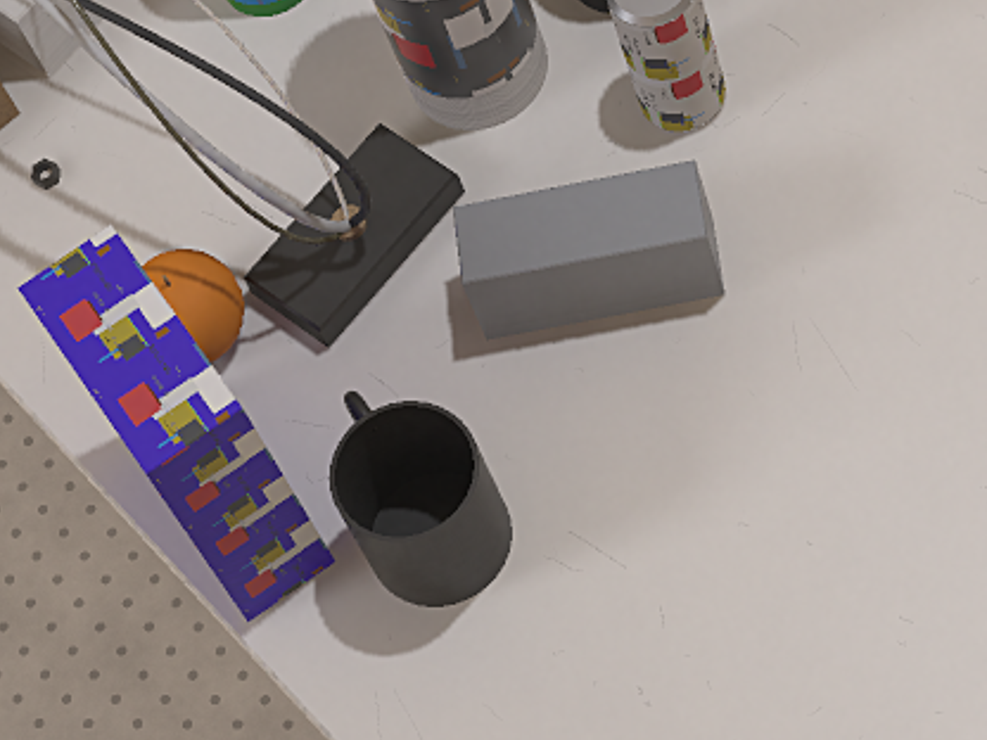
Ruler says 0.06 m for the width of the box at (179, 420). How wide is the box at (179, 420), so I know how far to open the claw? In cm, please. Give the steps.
True span = 6.0 cm (your figure)
Answer: 6.0 cm
